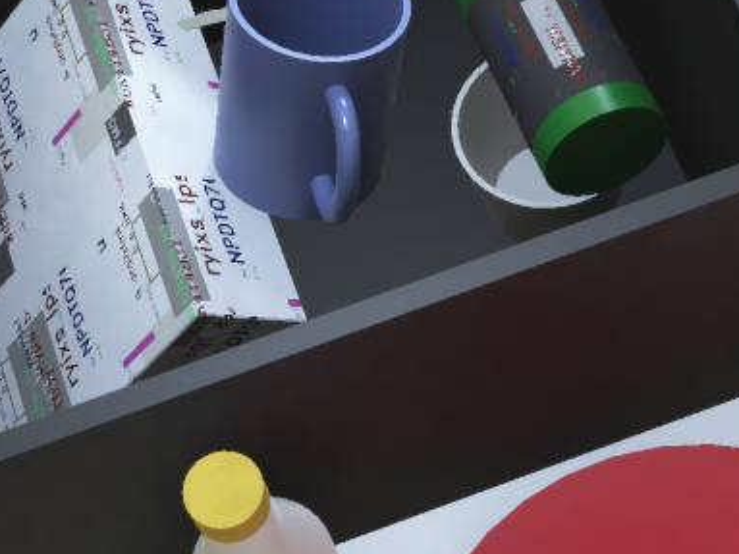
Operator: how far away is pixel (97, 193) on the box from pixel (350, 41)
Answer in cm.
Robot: Around 13.3 centimetres.
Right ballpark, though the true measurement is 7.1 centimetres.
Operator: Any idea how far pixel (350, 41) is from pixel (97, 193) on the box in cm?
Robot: 7.1 centimetres.
